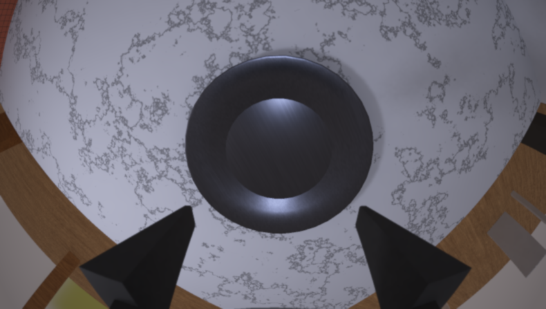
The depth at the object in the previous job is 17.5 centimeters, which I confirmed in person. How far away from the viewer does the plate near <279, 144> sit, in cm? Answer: That's 28.1 centimeters.
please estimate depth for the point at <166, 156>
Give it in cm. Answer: Maybe 29.8 centimeters.
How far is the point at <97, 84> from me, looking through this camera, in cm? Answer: Depth: 25.9 centimeters.
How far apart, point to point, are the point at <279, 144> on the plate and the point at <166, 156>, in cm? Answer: Estimated: 16.6 centimeters.
